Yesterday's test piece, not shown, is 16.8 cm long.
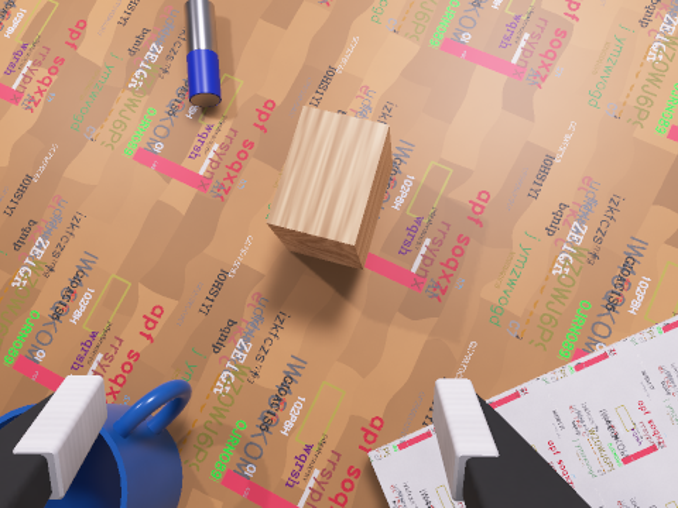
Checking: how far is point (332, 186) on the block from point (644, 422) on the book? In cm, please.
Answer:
21.4 cm
